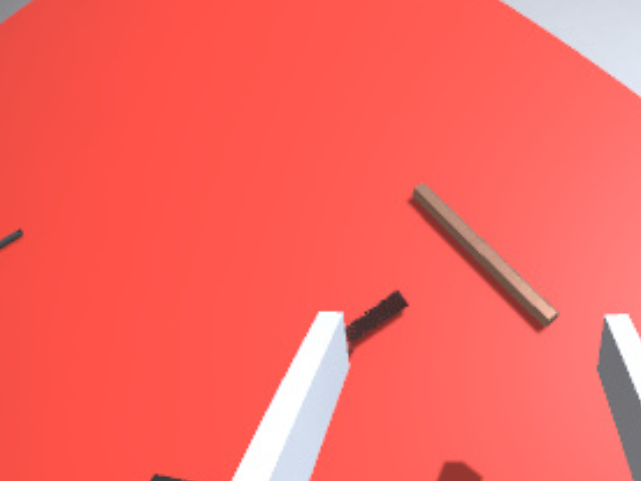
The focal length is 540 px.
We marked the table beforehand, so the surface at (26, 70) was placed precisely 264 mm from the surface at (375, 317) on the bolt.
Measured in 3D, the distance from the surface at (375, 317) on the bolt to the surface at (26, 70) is 264 mm.
